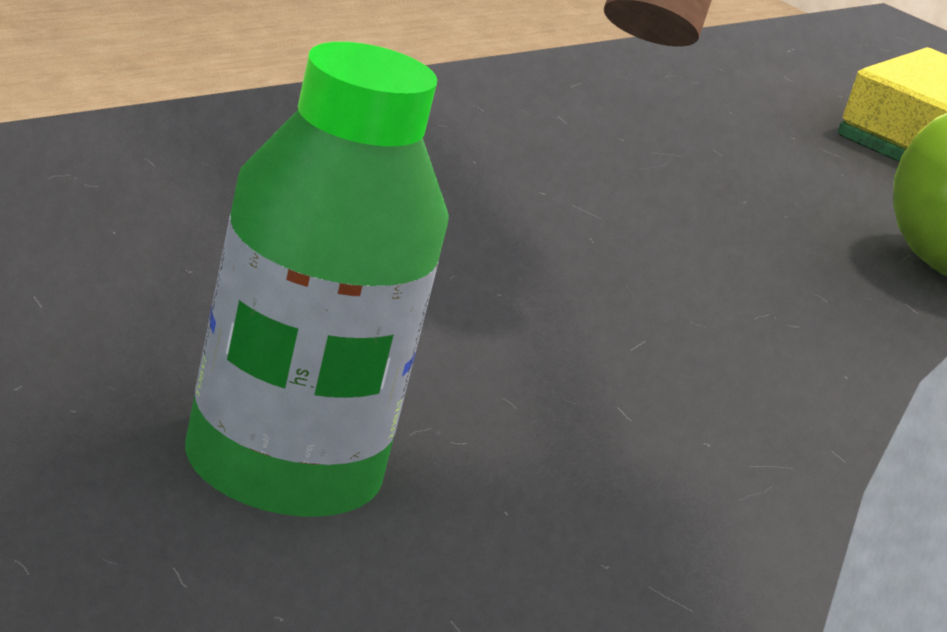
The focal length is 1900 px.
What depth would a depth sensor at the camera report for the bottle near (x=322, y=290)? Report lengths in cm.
Roughly 43cm.
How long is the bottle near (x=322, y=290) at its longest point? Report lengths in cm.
Roughly 11.4cm.
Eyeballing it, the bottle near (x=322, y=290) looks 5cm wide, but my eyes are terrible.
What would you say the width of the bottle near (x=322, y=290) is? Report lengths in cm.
Roughly 4.9cm.
